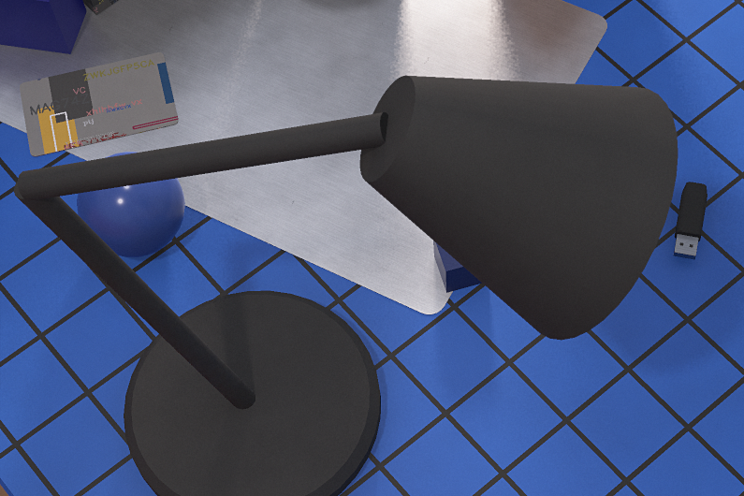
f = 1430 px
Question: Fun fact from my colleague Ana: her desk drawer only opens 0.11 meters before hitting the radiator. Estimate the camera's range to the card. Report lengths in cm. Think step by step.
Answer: Actual span ≈ 8.5 cm
Edge pixels: (26, 120), (171, 88)
Span in pixels = sqrt((171 - 26)^2 + (120 - 88)^2) = 148 px
Distance from the camera = focal length * actual span / span in pixels = 1430 * 8.5 / 148 = 82.1 cm
